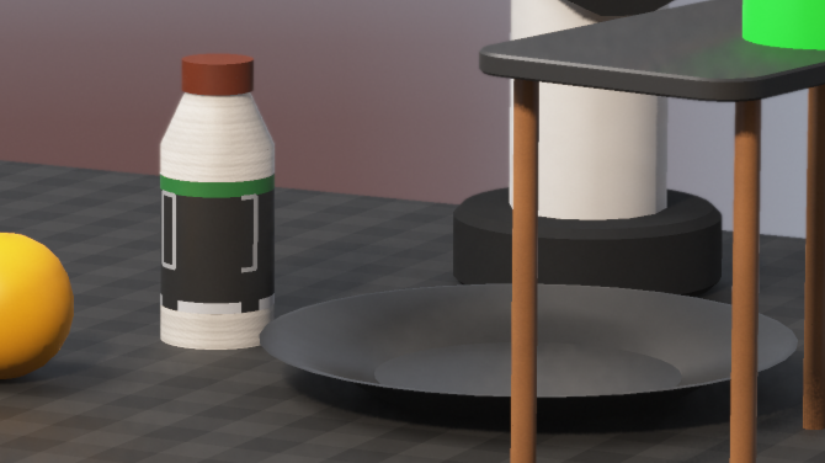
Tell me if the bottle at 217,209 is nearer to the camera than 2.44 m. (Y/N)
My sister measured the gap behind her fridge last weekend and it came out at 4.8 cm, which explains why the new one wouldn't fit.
Y

